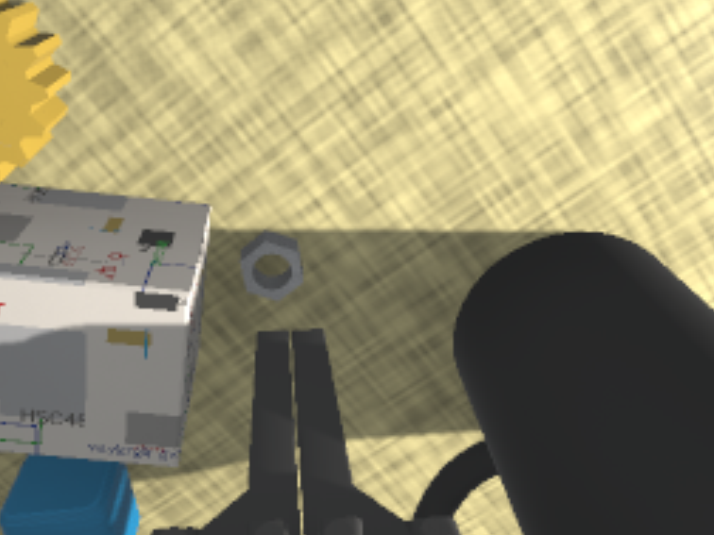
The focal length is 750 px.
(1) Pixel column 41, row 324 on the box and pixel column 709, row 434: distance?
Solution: around 13 centimeters
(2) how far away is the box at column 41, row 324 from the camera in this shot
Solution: around 15.3 centimeters
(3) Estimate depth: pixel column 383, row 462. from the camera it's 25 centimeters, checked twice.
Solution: 25 centimeters
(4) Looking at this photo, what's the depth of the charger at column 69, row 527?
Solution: around 20.7 centimeters
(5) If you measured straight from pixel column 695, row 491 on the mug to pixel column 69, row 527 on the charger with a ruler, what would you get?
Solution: around 16 centimeters
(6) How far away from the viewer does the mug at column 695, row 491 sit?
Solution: around 13.2 centimeters
